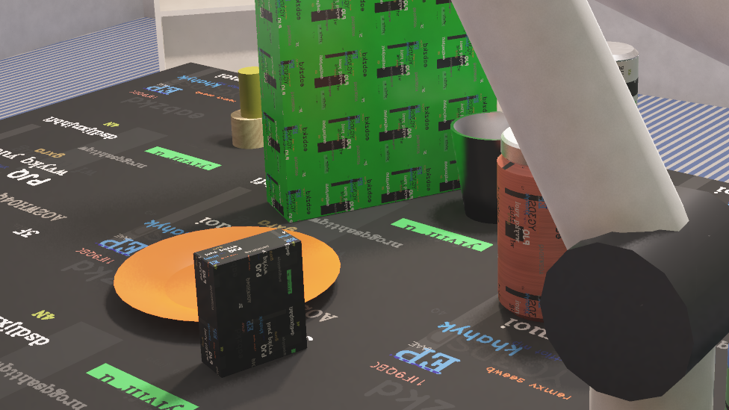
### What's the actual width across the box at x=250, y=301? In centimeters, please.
Maybe 7.4 cm.

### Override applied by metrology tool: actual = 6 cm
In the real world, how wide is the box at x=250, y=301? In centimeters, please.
Using the given value, 6 cm.

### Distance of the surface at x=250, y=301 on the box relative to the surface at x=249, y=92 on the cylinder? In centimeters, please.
It comes to 37 cm.

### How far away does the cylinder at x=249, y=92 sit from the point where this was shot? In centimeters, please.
That's 107.7 cm.

